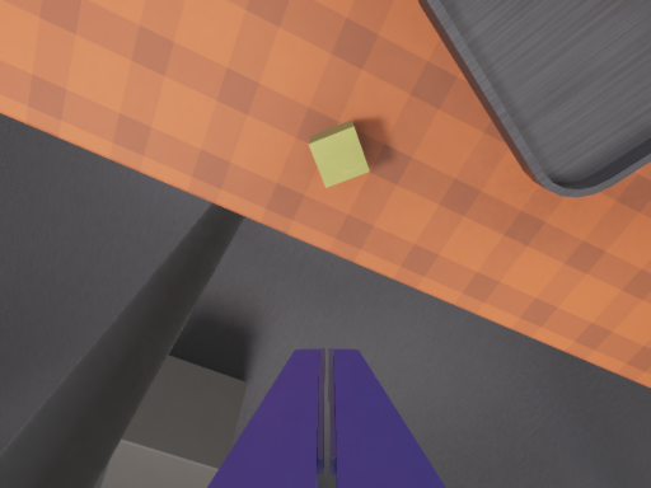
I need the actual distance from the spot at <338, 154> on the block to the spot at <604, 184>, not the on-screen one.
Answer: About 0.129 m
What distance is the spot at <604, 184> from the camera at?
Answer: About 0.188 m
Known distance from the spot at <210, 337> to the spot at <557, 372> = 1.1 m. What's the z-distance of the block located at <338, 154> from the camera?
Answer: About 0.175 m
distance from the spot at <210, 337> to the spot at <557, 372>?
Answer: 1.1 m
